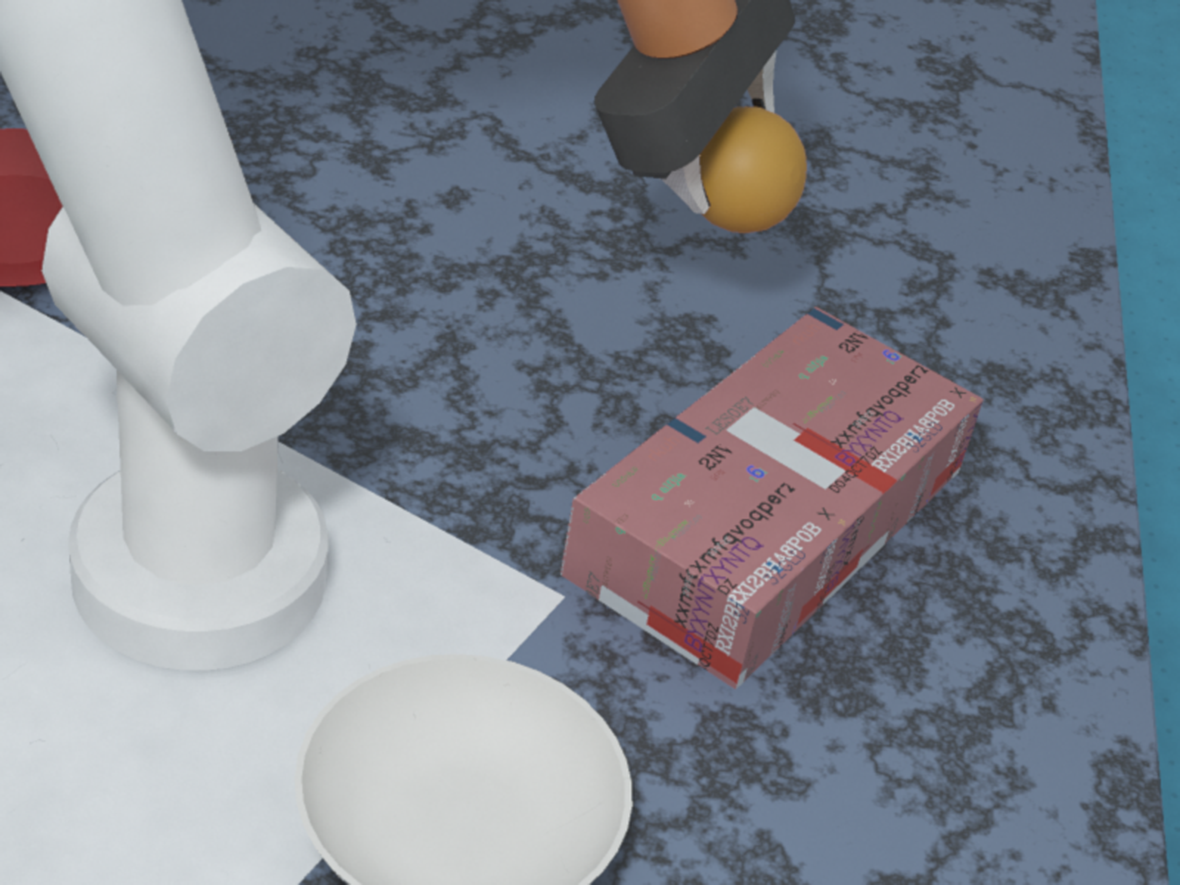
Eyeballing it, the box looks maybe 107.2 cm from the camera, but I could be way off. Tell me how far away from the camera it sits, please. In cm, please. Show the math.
Actual size ~ 12.0 cm
Endpoints: (692, 405), (854, 572)
Apparent size = sqrt((854 - 692)**2 + (572 - 405)**2) = 233 px
Focal length ~ 1970 px
Depth = focal length * actual size / apparent size = 1970 * 12.0 / 233 = 101.5 cm
